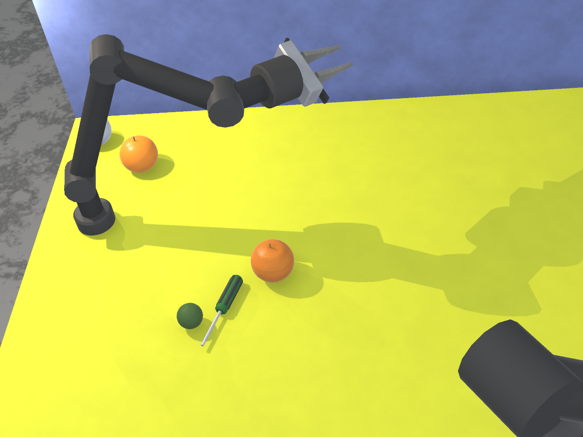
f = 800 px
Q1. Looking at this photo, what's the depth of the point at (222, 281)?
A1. about 1.38 meters

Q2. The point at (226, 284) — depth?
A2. about 1.38 meters

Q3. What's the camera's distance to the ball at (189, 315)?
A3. about 1.29 meters

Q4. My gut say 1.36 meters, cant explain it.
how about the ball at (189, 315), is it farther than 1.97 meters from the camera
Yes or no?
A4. no

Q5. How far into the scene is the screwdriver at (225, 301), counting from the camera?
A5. about 1.32 meters

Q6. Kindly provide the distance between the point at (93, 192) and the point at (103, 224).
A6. about 0.08 meters

